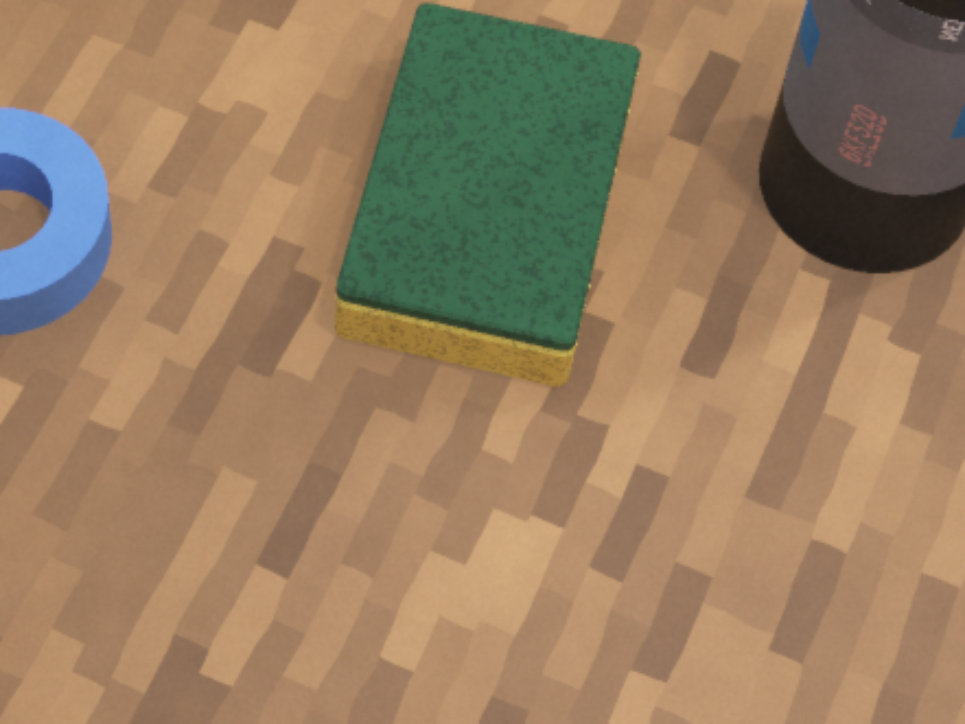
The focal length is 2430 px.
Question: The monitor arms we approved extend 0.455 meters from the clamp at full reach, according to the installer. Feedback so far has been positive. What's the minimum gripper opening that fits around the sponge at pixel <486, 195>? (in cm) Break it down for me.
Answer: Distance from the camera: about 65.0 cm
Edges: (370, 165), (603, 218)
Apparent size = sqrt((603 - 370)^2 + (218 - 165)^2) = 239 px
Real size = distance from the camera * apparent size / focal length = 65.0 * 239 / 2430 = 6.4 cm
